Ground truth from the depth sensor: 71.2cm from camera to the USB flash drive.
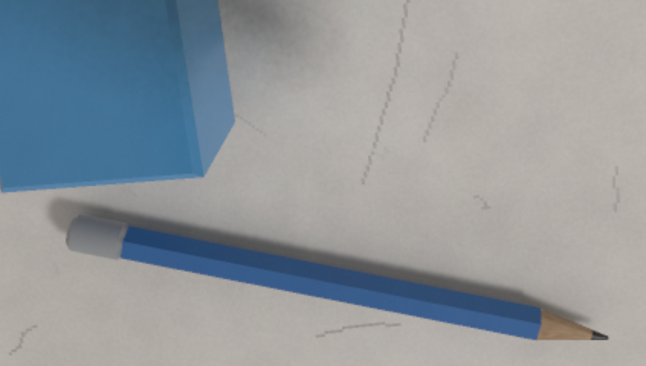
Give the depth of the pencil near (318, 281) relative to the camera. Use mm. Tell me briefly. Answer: Measured from the camera, the pencil near (318, 281) is 165 mm away.
